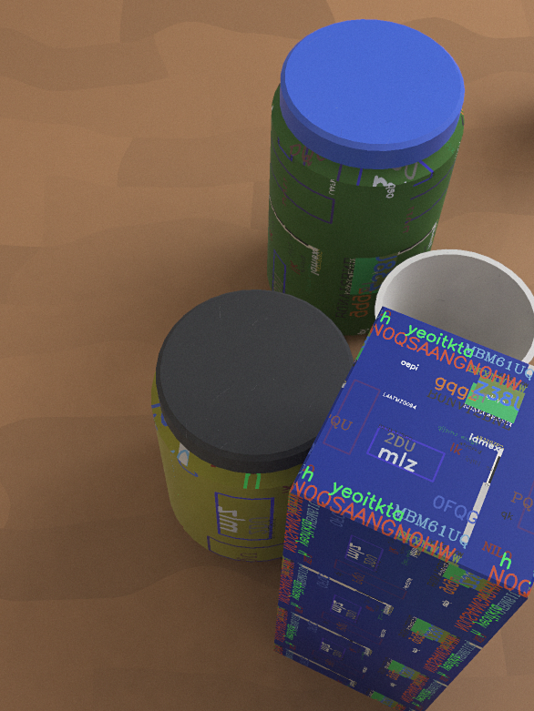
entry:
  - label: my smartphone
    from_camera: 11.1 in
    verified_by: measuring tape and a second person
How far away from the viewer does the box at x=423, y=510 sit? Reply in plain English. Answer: The depth of the box at x=423, y=510 is 10 in.
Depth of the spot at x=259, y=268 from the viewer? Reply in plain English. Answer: The range from the camera to the spot at x=259, y=268 is 20.9 in.
